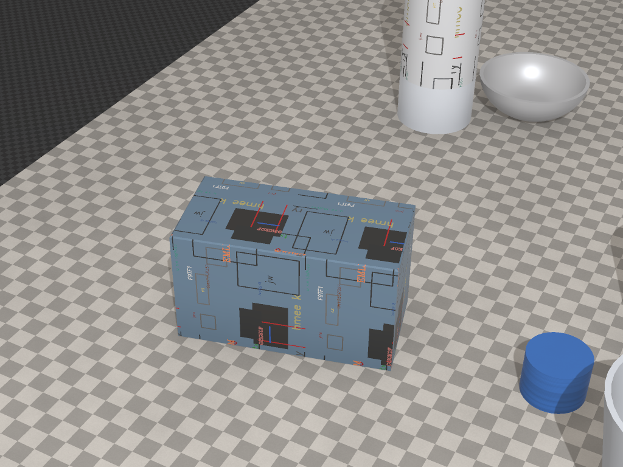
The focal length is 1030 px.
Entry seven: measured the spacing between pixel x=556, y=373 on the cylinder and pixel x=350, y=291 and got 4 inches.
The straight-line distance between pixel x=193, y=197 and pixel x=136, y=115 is 8.2 inches.
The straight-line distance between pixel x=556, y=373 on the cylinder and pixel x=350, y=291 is 4 inches.
